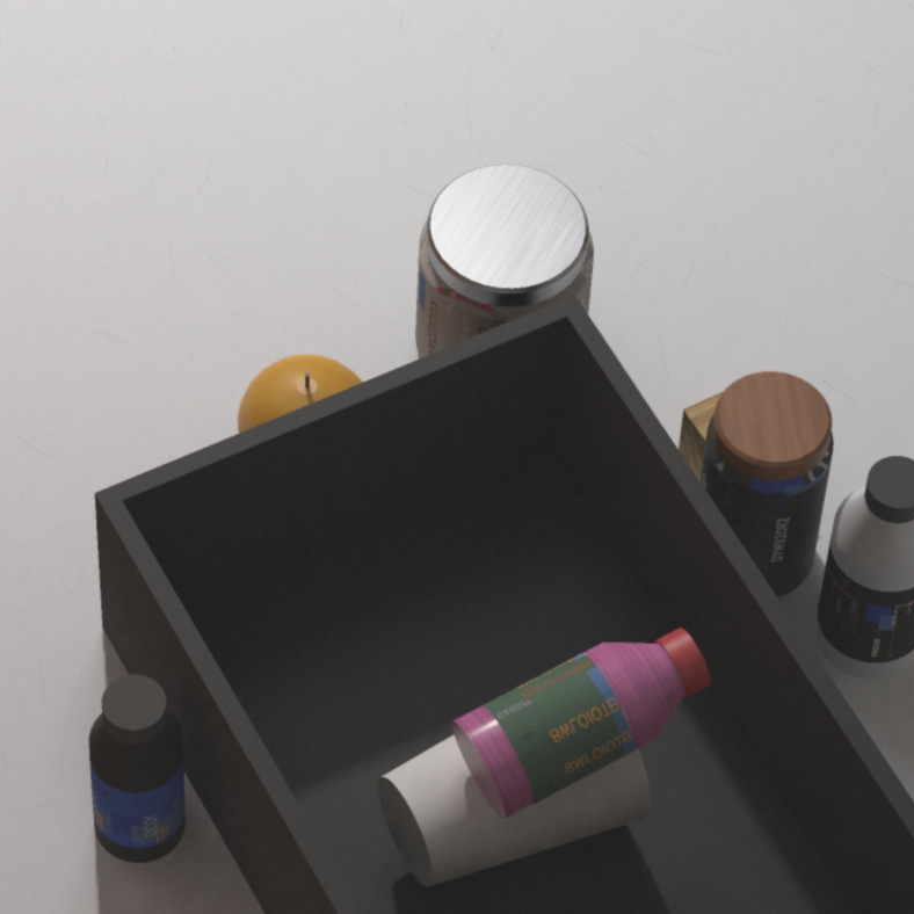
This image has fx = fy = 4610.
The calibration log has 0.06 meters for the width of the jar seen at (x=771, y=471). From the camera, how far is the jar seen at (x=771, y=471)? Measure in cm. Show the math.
Real size ≈ 6.0 cm (from the question)
Endpoints: (702, 470), (825, 492)
Size in pixels = sqrt((825 - 702)^2 + (492 - 470)^2) = 125 px
Depth = focal length * real size / size in pixels = 4610 * 6.0 / 125 = 221.3 cm
